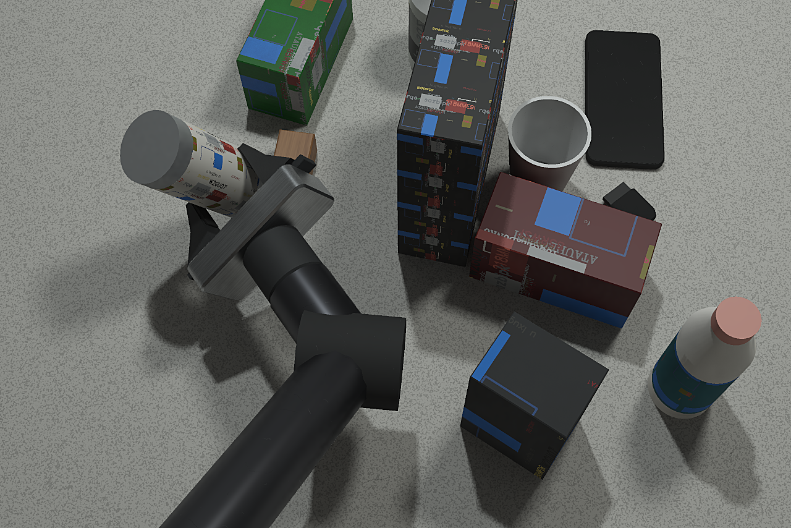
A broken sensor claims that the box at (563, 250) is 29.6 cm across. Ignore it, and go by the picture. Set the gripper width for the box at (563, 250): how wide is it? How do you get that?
Distance ≈ 79.4 cm
Opposite edges: (480, 224), (646, 277)
Size in pixels = sqrt((646 - 480)^2 + (277 - 224)^2) = 174 px
Focal length ≈ 1030 px
Real size = distance * size in pixels / focal length = 79.4 * 174 / 1030 = 13.4 cm
